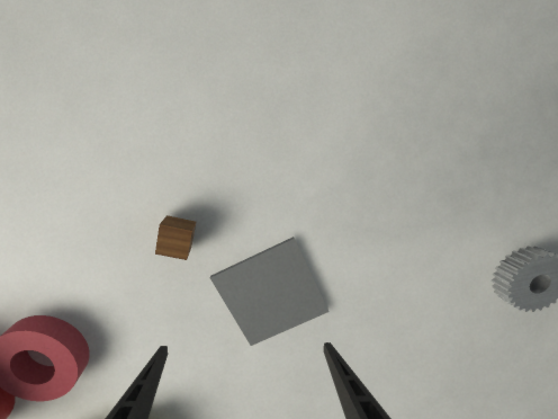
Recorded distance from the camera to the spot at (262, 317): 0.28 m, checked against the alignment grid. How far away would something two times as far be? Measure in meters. 0.56 m
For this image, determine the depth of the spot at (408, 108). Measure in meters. 0.255 m
